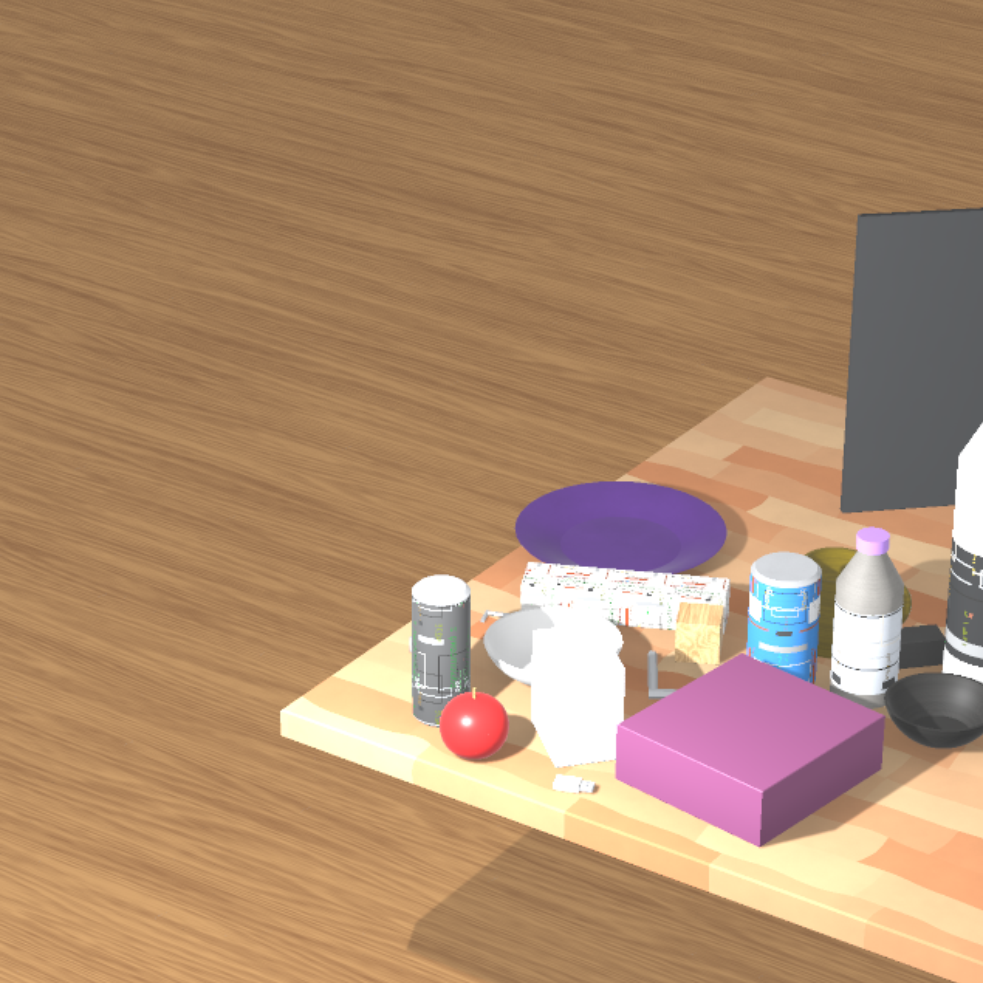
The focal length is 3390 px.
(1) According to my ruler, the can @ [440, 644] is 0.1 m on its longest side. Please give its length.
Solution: 0.1 m
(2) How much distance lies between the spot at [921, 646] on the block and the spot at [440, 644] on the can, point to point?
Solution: around 0.36 m
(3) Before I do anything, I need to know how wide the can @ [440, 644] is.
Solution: around 0.04 m
